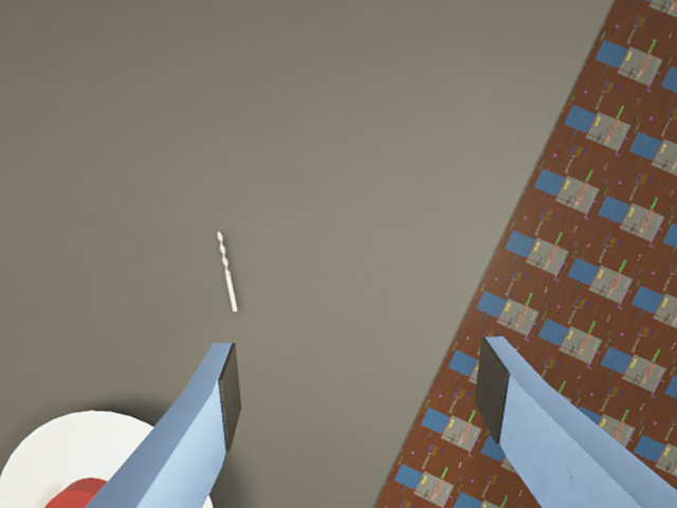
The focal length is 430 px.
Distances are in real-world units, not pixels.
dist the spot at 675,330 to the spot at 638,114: 60.6 centimeters
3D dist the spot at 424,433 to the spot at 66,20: 126.3 centimeters
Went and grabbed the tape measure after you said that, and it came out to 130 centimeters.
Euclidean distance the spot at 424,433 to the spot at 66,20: 130 centimeters
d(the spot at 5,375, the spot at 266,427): 23.8 centimeters
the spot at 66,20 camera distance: 36.2 centimeters
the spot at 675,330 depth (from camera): 123.3 centimeters
